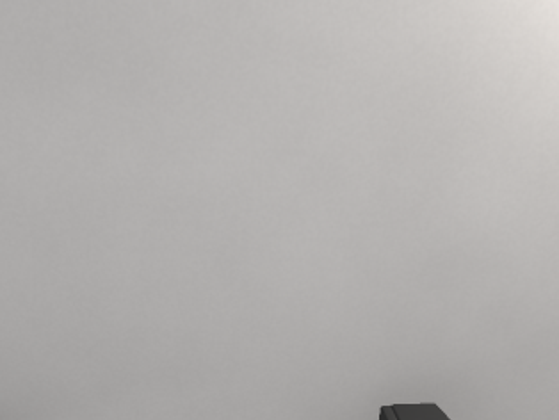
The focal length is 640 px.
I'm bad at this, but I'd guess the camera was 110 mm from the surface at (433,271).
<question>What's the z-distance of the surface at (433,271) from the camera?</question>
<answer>Approx. 126 mm</answer>
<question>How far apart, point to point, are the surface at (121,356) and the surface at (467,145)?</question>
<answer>Approx. 74 mm</answer>
